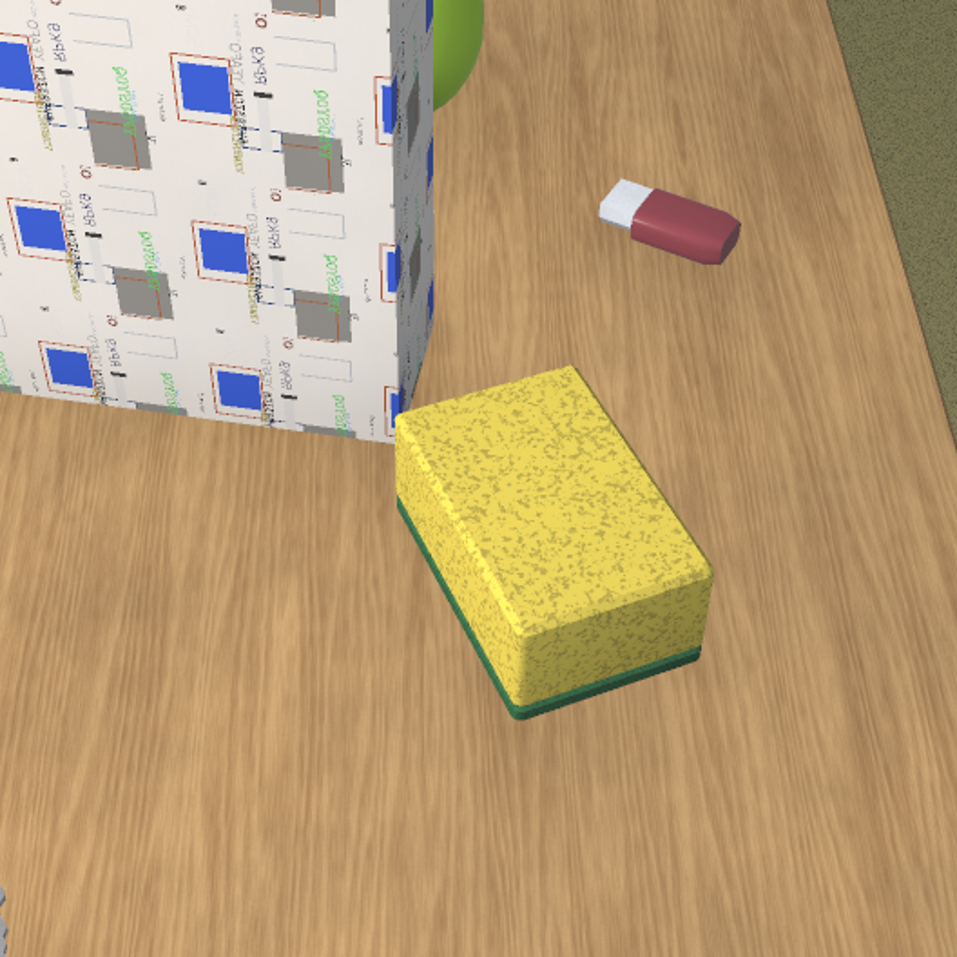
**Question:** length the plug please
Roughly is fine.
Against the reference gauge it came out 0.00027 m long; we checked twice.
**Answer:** About 0.05 m, going by the photo. Is 0.00027 m a typo?

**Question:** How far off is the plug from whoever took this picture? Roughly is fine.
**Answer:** 0.65 m

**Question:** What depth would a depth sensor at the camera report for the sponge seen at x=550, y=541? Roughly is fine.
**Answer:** 0.5 m

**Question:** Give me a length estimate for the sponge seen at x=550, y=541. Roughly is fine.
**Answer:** 0.1 m

